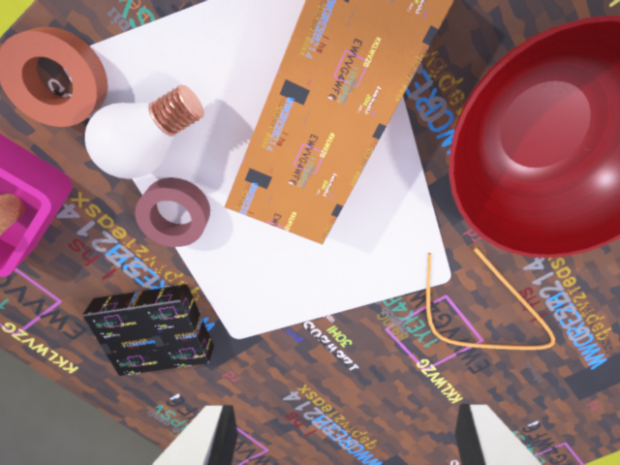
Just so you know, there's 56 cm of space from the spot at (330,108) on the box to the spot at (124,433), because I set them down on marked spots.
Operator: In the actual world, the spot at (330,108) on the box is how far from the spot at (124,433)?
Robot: 56 cm.
